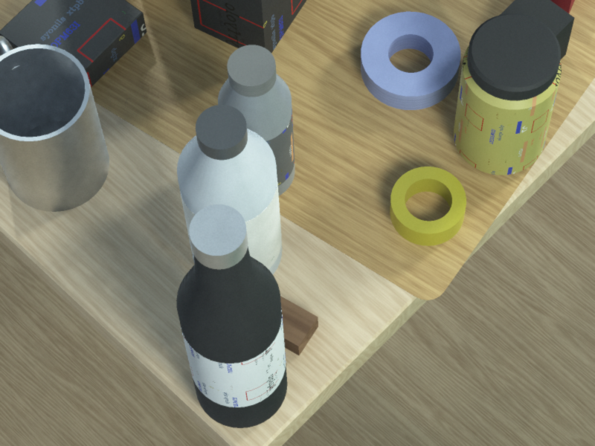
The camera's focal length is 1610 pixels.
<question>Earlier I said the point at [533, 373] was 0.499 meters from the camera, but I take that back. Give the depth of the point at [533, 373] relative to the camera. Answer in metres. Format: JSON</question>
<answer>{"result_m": 2.029}</answer>
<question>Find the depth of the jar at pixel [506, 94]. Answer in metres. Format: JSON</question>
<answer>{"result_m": 1.014}</answer>
